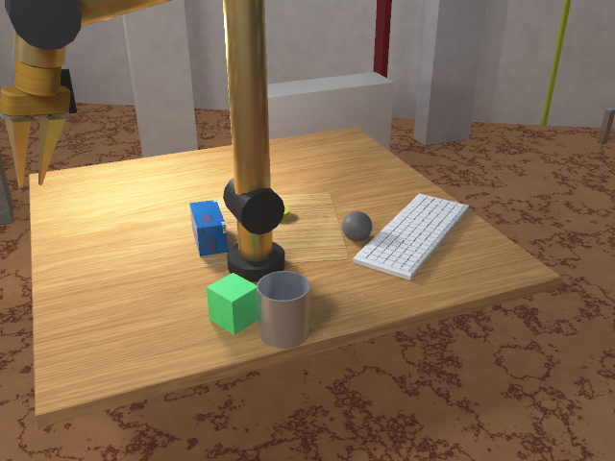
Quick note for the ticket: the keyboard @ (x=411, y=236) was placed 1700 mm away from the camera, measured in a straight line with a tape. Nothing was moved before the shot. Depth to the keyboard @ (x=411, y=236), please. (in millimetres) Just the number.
1700
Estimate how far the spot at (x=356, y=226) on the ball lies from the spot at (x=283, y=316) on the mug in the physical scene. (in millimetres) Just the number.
465
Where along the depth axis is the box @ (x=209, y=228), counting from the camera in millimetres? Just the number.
1617
